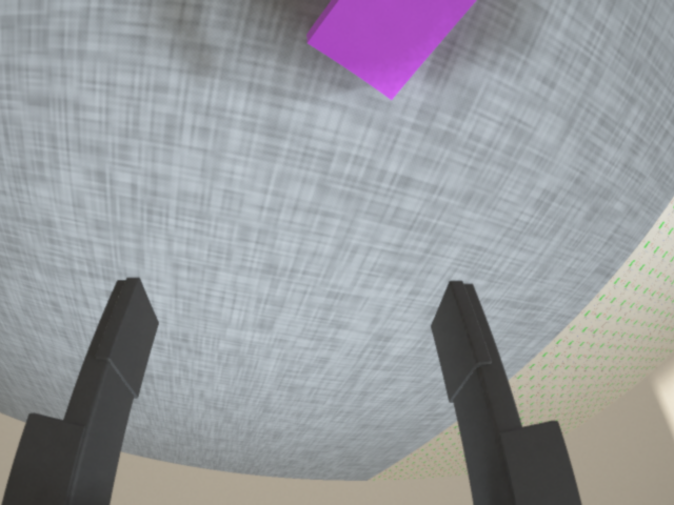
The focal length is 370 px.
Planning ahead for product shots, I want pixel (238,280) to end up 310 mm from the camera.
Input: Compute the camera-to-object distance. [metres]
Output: The camera is separated from pixel (238,280) by 0.327 metres.
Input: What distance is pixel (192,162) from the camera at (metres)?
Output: Relative to the camera, pixel (192,162) sits at a depth of 0.246 metres.
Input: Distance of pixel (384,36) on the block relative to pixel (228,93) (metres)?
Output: The straight-line distance between pixel (384,36) on the block and pixel (228,93) is 0.105 metres.
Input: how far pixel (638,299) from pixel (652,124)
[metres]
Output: The direct distance between pixel (638,299) and pixel (652,124) works out to 2.623 metres.
